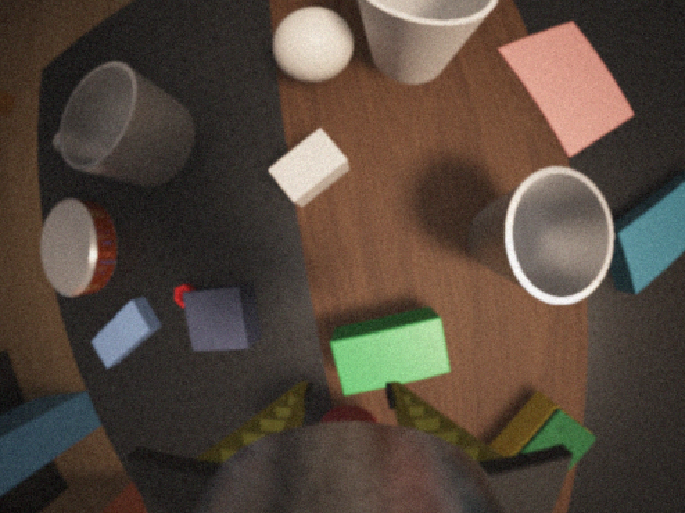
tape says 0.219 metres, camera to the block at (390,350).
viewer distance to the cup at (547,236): 0.213 metres
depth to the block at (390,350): 0.219 metres
